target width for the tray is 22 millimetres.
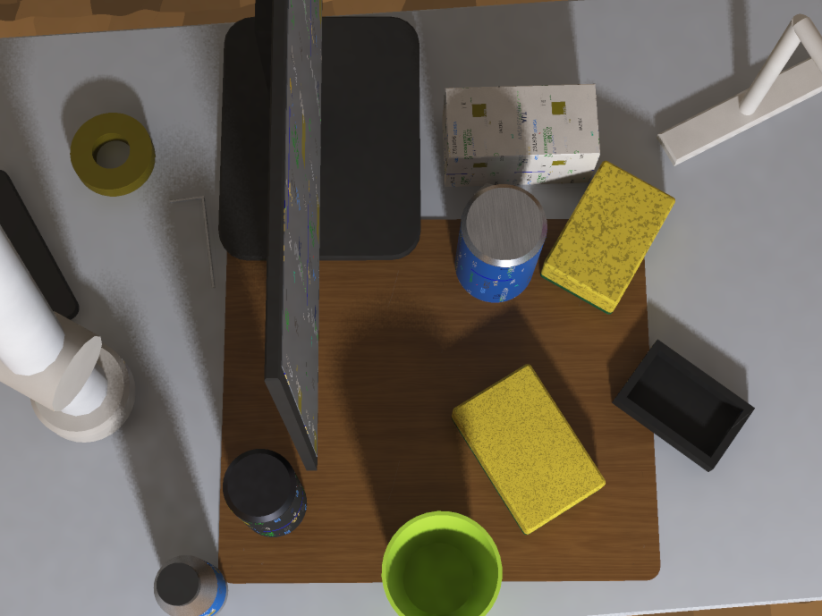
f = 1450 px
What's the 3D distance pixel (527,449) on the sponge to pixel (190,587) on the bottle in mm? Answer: 286 millimetres
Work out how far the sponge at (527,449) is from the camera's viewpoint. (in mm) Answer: 1143 millimetres
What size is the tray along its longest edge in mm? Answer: 95 millimetres
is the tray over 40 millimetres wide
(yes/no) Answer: Yes
